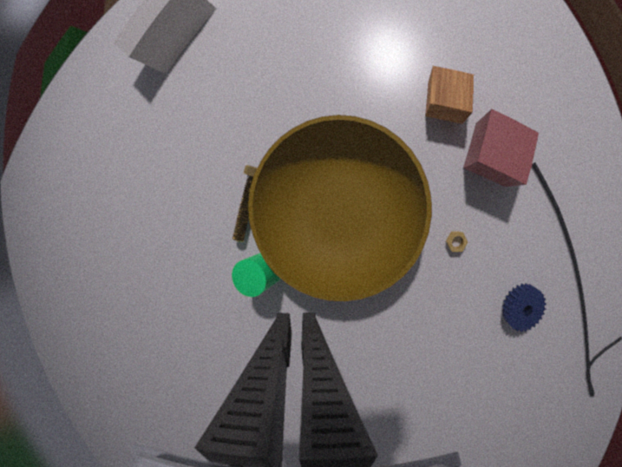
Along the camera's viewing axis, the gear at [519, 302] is 151 millimeters out.
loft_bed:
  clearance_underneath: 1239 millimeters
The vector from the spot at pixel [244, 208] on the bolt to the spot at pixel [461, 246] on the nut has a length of 155 millimeters.
